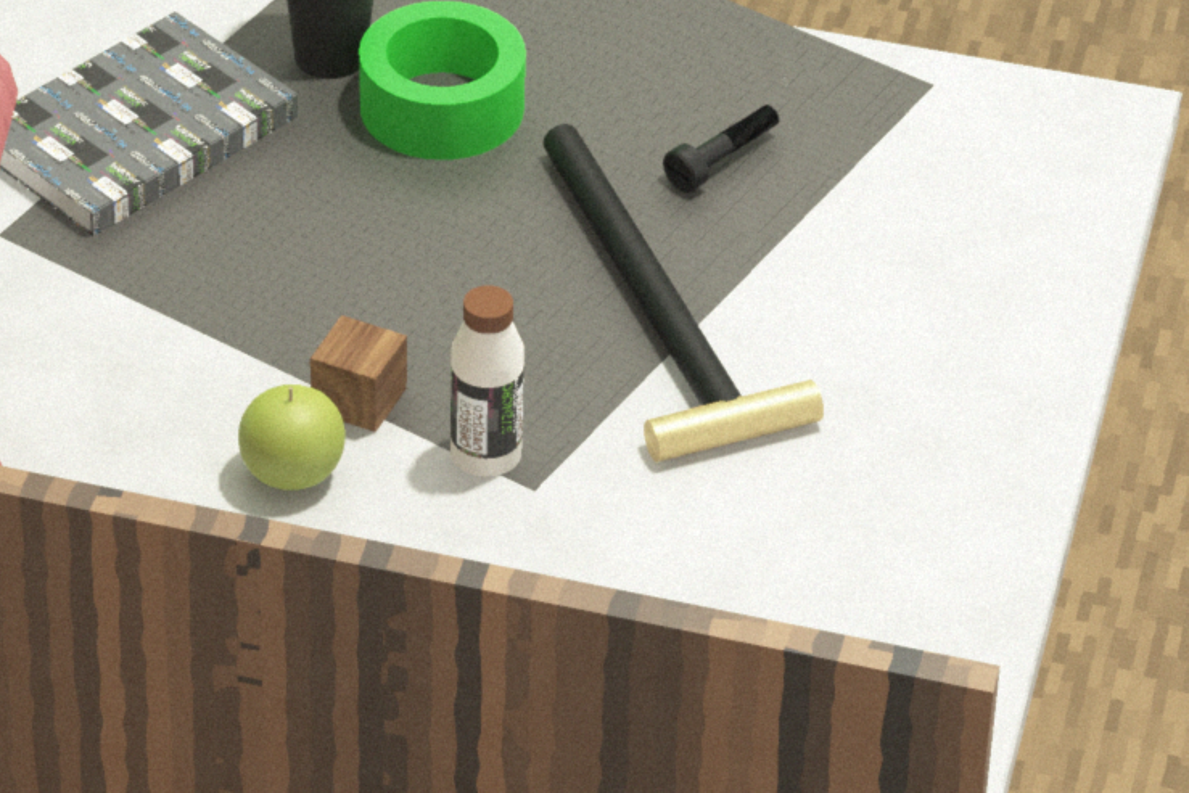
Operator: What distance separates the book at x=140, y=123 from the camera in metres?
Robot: 3.33 meters
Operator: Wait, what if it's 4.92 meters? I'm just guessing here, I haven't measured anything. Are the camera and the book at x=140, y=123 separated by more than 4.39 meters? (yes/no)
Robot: No
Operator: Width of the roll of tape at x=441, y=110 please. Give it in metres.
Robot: 0.11 meters
